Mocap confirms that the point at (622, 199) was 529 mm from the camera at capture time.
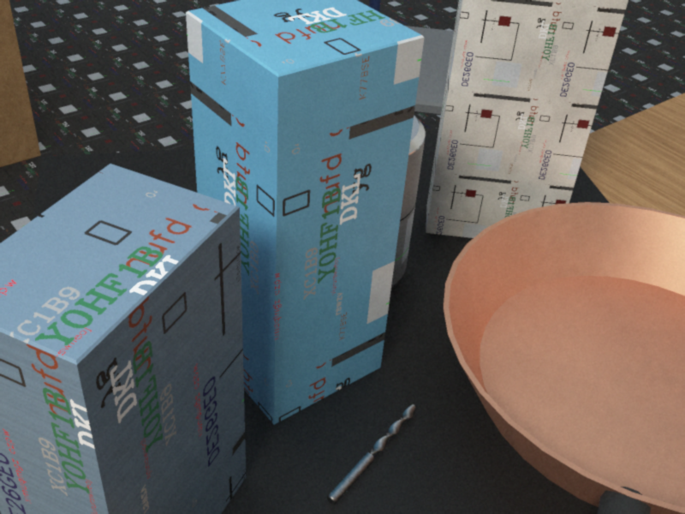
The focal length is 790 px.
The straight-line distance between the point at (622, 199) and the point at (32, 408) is 421 mm.
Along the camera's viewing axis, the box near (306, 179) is 288 mm out.
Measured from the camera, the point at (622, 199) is 529 mm away.
